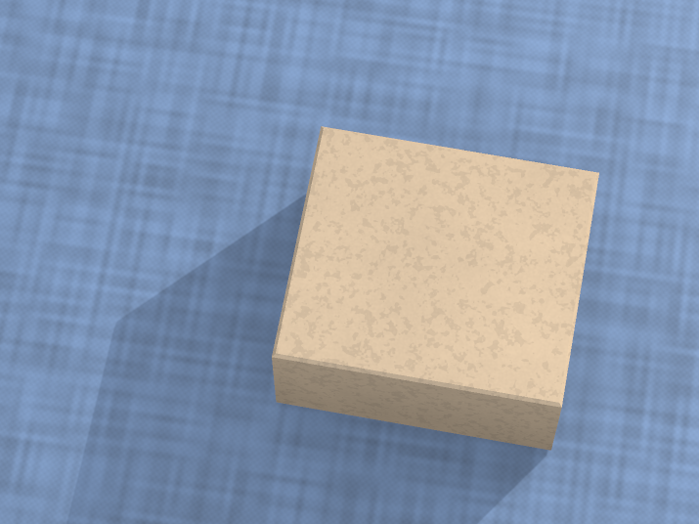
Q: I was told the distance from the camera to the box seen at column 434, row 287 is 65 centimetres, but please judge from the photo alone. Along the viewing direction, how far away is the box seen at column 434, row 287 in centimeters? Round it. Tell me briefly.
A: Estimated at 55 centimetres.
